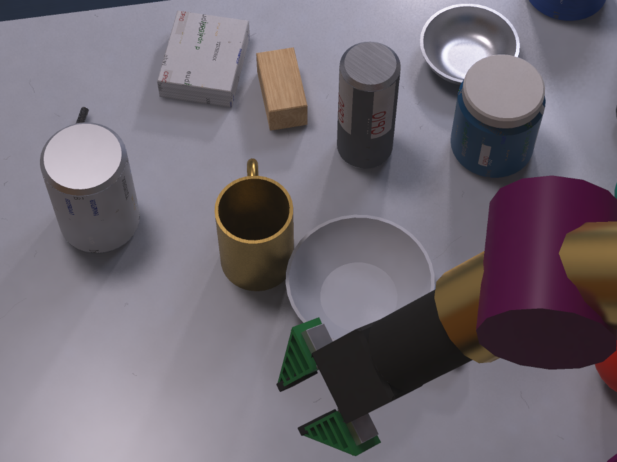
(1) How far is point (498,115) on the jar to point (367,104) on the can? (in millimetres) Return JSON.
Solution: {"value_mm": 116}
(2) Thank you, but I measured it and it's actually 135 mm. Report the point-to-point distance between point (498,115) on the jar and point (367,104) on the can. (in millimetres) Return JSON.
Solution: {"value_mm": 135}
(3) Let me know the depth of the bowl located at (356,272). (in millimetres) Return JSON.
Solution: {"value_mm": 1402}
